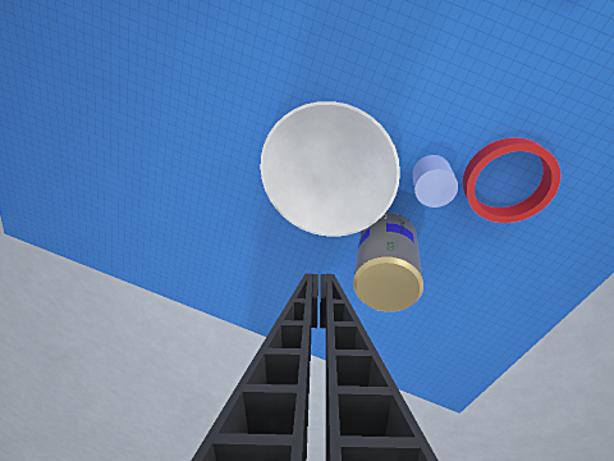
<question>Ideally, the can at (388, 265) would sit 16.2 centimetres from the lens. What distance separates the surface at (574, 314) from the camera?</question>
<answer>~121.5 centimetres.</answer>
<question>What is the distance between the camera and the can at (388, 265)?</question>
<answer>~33.5 centimetres.</answer>
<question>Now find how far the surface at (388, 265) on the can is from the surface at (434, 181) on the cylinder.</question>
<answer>~10.2 centimetres.</answer>
